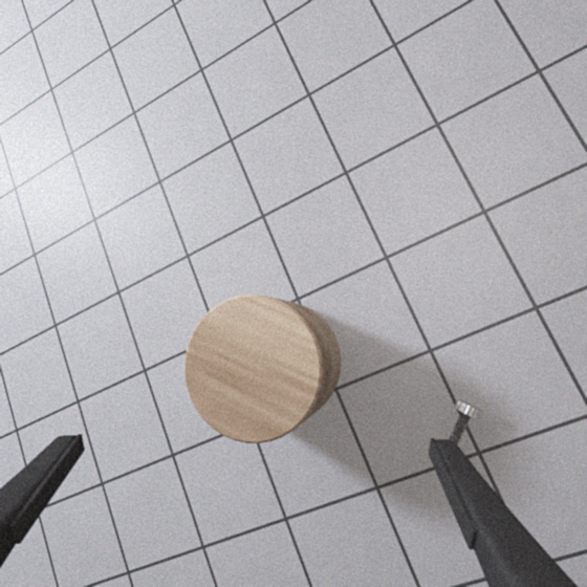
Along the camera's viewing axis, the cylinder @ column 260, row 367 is 0.144 m out.
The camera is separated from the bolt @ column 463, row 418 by 0.155 m.
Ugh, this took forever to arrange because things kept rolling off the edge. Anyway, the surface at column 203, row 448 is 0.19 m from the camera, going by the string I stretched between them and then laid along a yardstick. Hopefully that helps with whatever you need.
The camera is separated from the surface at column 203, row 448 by 0.19 m.
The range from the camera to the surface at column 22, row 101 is 0.239 m.
